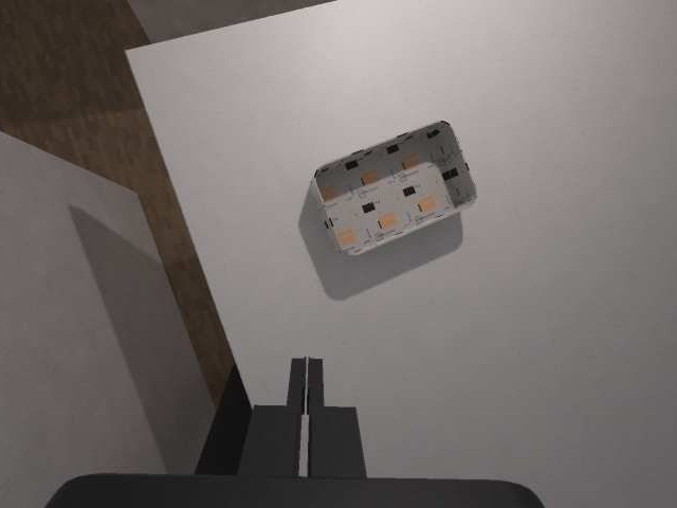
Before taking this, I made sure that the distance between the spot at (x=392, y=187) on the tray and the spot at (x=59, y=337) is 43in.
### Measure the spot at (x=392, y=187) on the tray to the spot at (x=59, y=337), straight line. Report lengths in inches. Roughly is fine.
43

